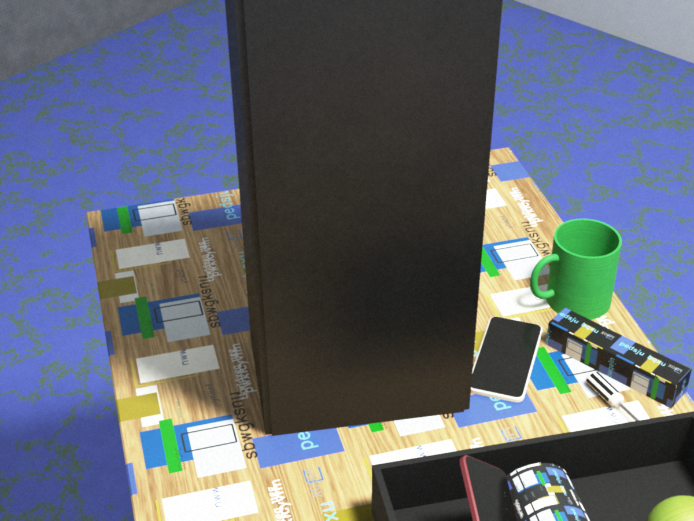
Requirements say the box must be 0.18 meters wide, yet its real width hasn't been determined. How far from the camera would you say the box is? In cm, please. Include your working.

Physical span ≈ 5.4 cm
Endpoints: (608, 375), (627, 338)
Span in the image = √((627 - 608)² + (375 - 338)²) = 42 px
Focal length ≈ 1150 px
Distance from the camera = focal length · physical span / span in the image = 1150 · 5.4 / 42 = 147.9 cm
